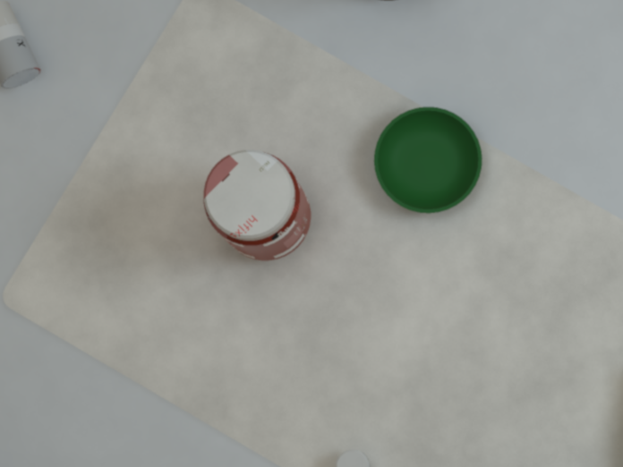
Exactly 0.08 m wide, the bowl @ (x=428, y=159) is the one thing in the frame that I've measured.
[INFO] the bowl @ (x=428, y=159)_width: 0.08 m
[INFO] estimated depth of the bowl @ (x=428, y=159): 1.25 m
